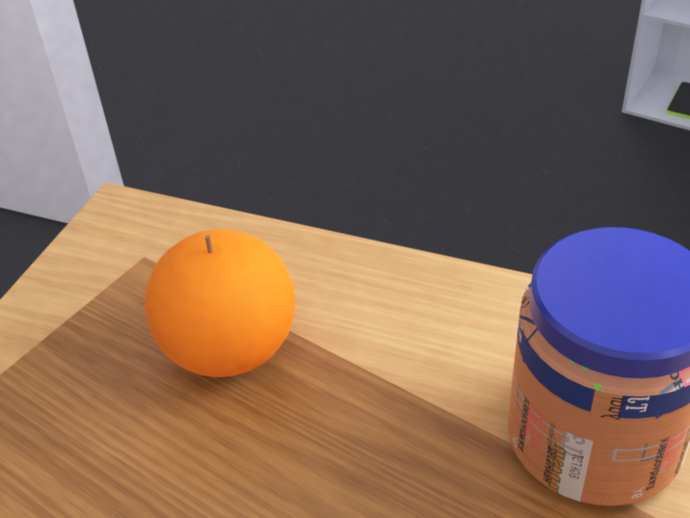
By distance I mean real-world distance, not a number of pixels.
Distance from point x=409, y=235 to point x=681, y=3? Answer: about 31.8 in
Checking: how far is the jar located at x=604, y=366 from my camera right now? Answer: about 14.5 in
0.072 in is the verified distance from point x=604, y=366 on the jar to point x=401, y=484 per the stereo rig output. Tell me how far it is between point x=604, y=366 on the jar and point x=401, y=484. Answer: Roughly 5 in. The 0.072 in figure must have the wrong number or unit.
